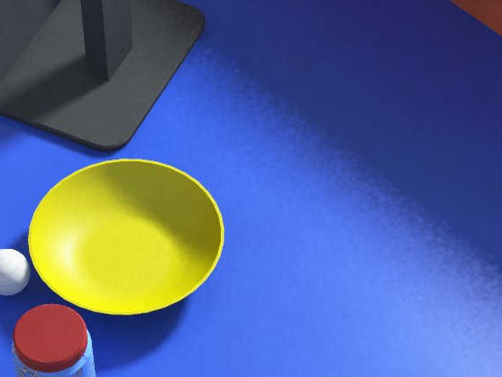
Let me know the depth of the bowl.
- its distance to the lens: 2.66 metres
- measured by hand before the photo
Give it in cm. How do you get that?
Distance from the camera: about 266.0 cm (from the question)
So the depth is 266.0 cm.
